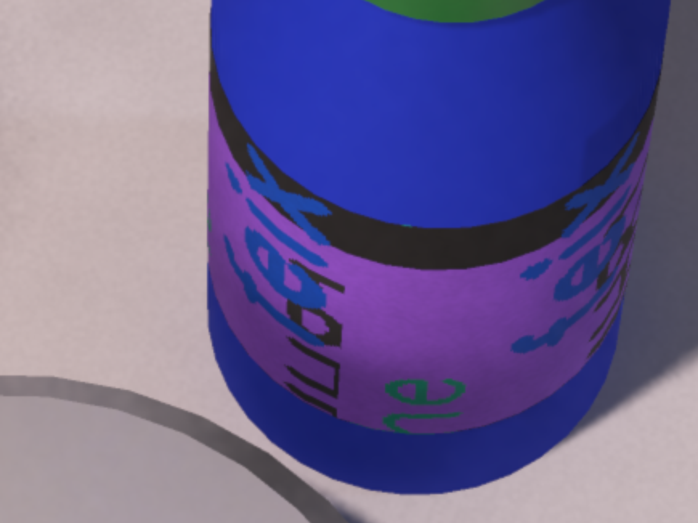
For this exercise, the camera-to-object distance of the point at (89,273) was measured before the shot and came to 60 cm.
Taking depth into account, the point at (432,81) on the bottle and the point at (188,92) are 9.3 cm apart.
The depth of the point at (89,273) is 60 cm.
